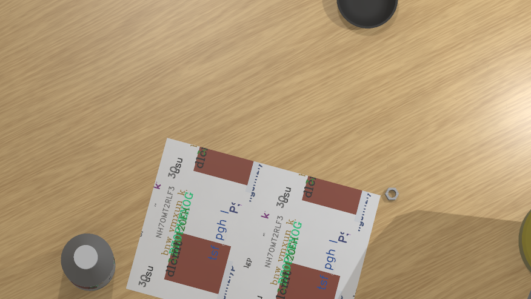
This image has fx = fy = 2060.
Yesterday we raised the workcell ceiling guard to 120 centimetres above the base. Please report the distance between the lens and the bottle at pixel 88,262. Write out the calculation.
Physical size: about 6.7 cm
Edge pixels: (66, 276), (110, 247)
Size in the image = sqrt((110 - 66)^2 + (276 - 247)^2) = 53 px
Depth = focal length * physical size / size in the image = 2060 * 6.7 / 53 = 260.4 cm
